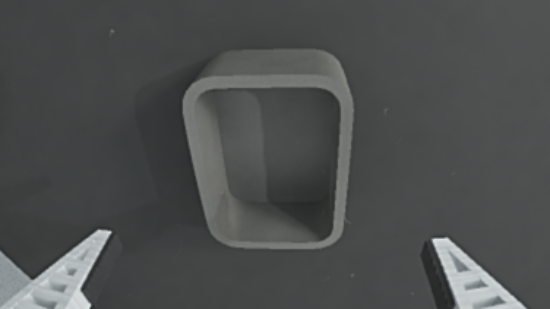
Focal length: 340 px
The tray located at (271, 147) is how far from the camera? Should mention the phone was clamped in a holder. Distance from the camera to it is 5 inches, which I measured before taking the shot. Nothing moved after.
5 inches.
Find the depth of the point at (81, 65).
4.6 inches.
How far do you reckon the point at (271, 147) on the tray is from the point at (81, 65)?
I get 3.3 inches.
